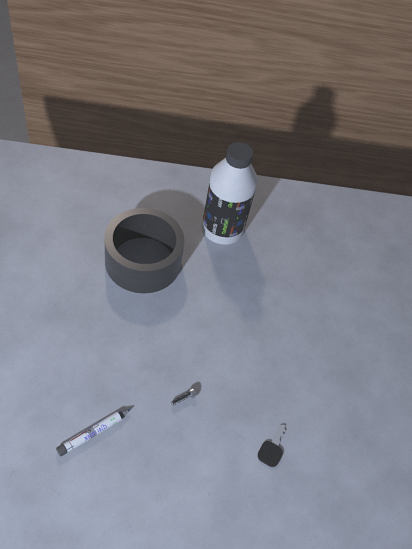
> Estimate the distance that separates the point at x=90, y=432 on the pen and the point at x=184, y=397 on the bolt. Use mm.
approx. 106 mm
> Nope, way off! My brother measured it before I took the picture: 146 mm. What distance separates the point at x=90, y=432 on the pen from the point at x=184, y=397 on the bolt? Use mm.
146 mm
